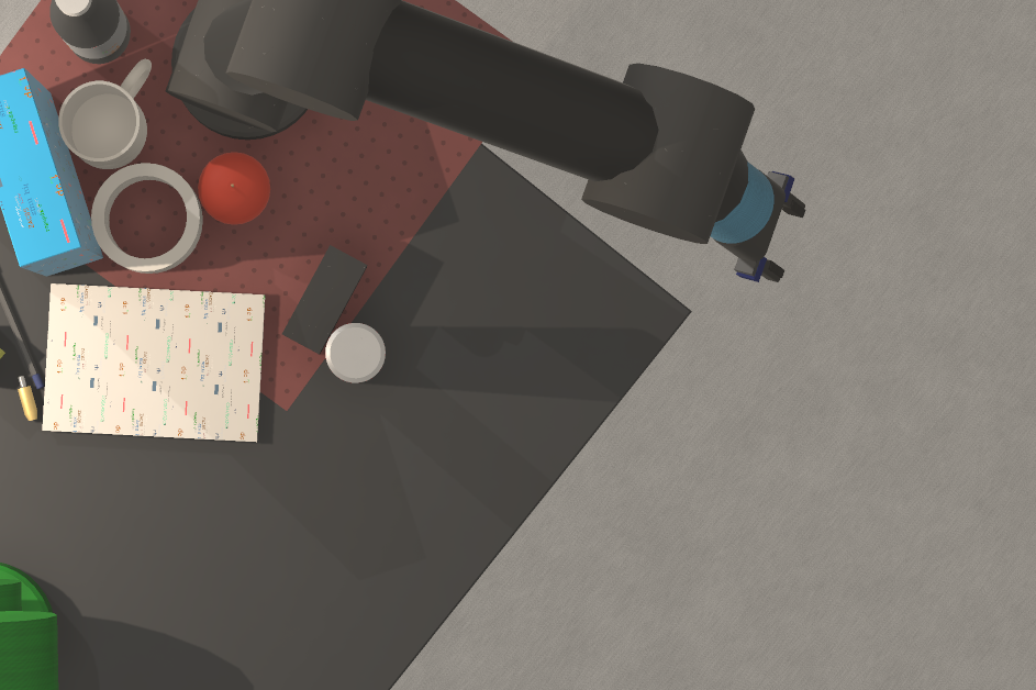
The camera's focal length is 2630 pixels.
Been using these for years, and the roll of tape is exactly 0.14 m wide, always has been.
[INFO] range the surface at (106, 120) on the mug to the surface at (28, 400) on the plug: 0.37 m
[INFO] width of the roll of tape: 0.14 m
